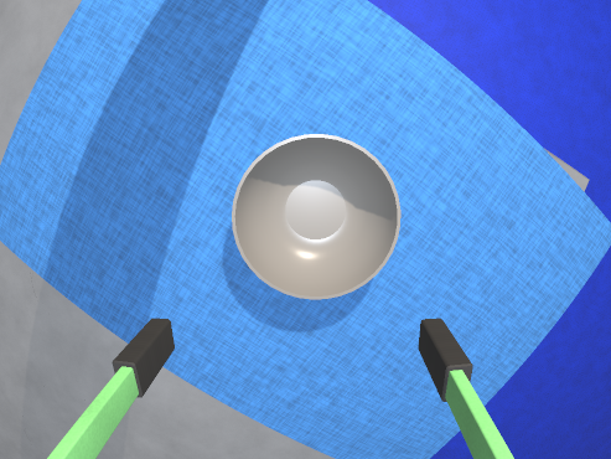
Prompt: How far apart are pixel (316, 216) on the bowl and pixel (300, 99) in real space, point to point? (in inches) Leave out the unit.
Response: 4

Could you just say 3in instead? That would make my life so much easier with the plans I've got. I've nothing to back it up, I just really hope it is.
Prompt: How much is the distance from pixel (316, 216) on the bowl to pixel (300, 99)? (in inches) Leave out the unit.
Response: 4

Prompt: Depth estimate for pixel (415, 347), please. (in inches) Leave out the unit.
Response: 16

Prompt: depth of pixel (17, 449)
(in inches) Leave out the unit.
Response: 19

